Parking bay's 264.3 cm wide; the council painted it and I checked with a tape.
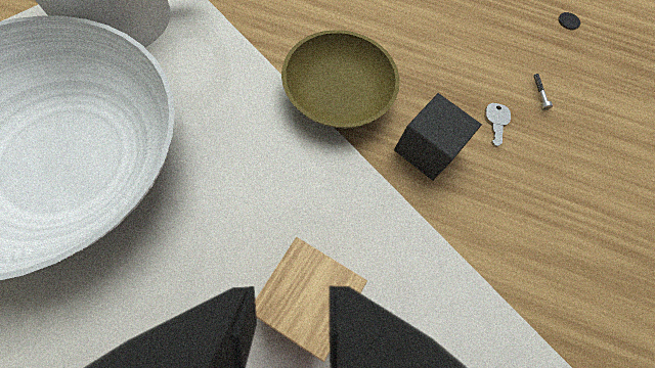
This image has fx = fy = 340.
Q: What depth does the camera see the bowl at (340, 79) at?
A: about 25.8 cm
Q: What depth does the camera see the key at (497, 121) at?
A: about 25.8 cm
